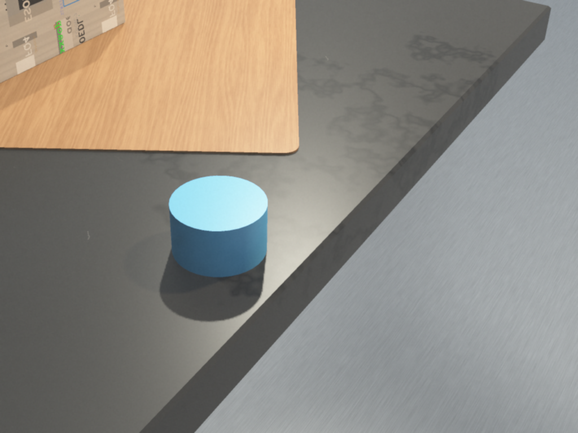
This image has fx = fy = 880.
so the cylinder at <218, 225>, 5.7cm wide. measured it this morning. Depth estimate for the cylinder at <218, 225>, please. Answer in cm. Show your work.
Actual size ≈ 5.7 cm (your figure)
Endpoints: (170, 226), (267, 226)
Size in the image = 267 − 170 = 97 px
Depth = focal length × actual size ÷ size in the image = 880 × 5.7 ÷ 97 = 51.7 cm
